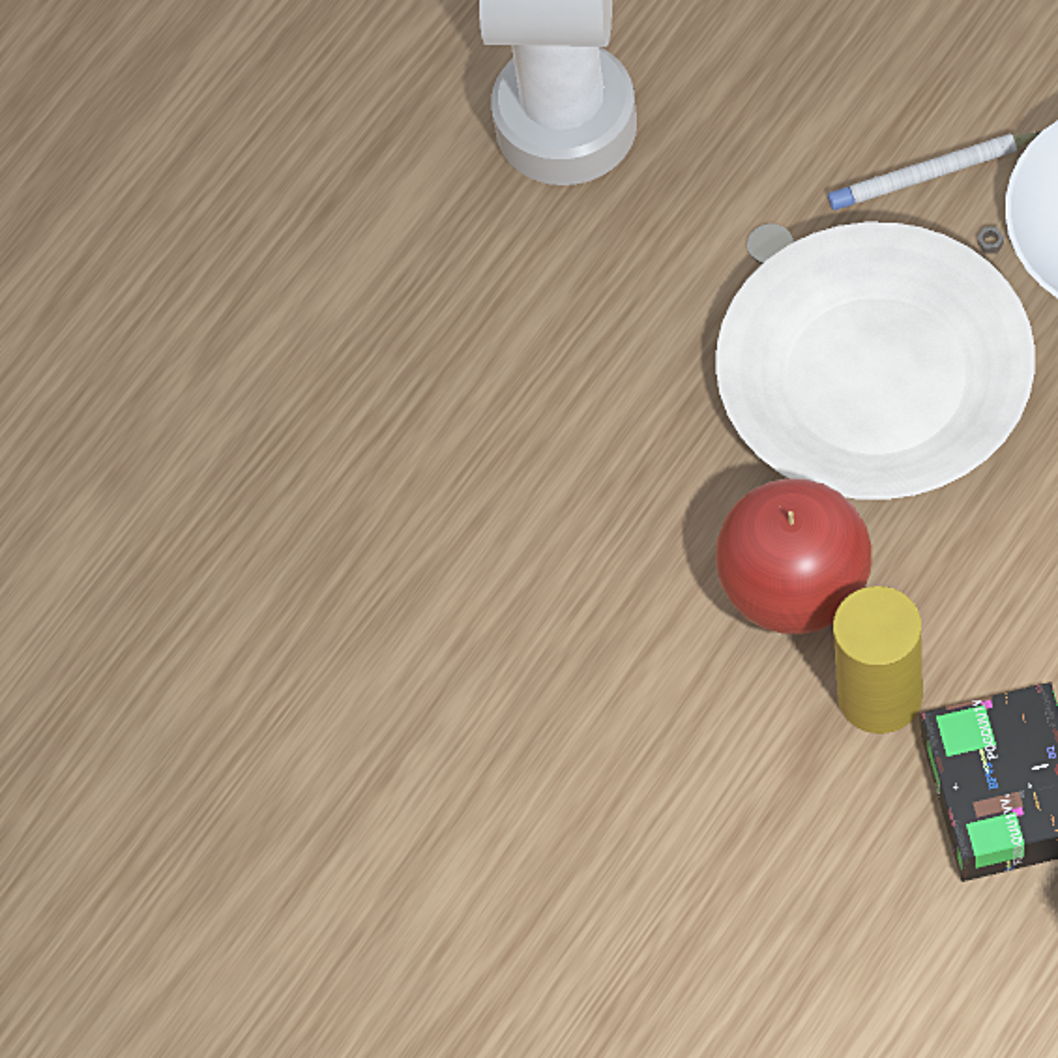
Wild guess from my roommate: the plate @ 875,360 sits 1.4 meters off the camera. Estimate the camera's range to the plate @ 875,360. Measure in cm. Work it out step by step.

Physical size ≈ 17.1 cm
Edges: (716, 361), (1034, 361)
Apparent size = 1034 - 716 = 318 px
Focal length ≈ 4620 px
Depth = focal length * physical size / apparent size = 4620 * 17.1 / 318 = 248.4 cm
